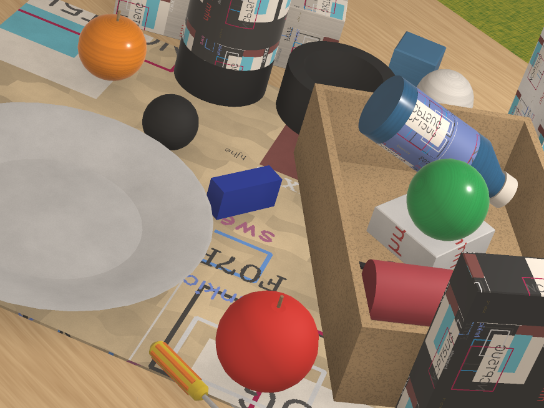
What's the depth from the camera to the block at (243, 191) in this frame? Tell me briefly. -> Depth: 1.091 meters.
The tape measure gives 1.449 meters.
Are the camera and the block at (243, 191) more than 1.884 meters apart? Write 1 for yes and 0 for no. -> 0
